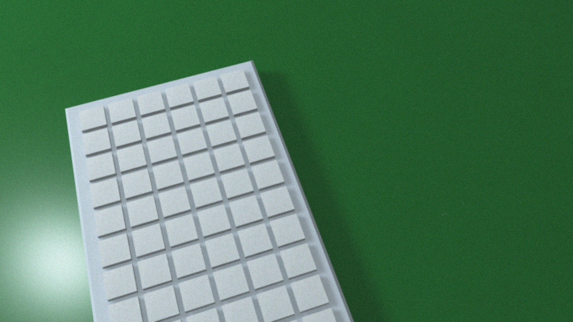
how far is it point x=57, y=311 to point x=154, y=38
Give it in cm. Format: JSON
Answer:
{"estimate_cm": 20.6}
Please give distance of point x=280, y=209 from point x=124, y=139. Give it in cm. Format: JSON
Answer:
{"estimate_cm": 11}
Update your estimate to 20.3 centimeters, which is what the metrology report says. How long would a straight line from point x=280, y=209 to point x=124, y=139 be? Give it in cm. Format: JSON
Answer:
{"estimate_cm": 20.3}
